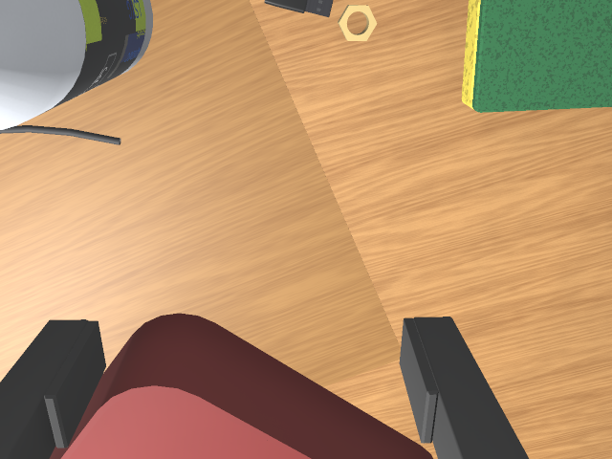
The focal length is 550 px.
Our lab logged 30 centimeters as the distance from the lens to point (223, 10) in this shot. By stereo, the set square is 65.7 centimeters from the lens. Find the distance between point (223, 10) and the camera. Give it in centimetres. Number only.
30
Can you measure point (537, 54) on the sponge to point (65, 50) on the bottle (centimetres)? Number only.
22.7
